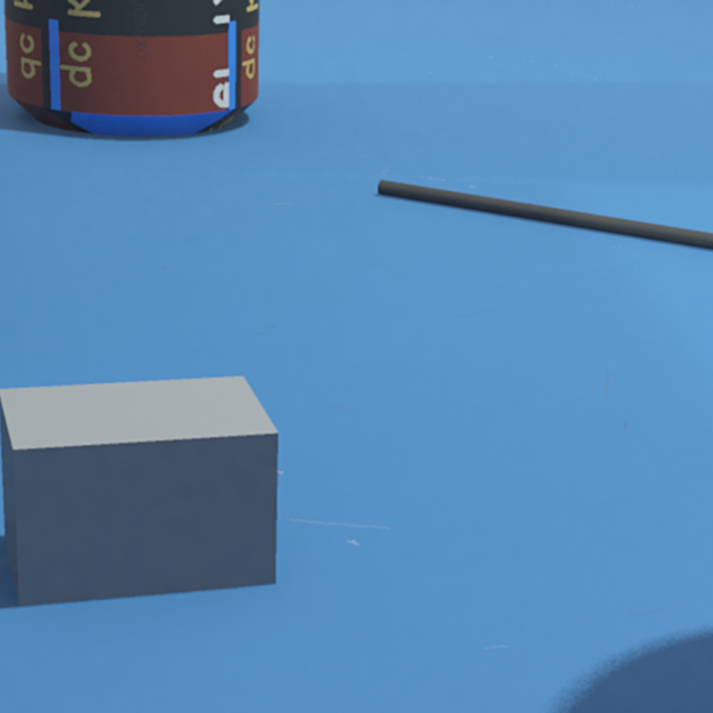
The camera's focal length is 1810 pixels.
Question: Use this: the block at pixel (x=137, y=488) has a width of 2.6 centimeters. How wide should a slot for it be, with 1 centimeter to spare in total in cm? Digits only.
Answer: 3.6

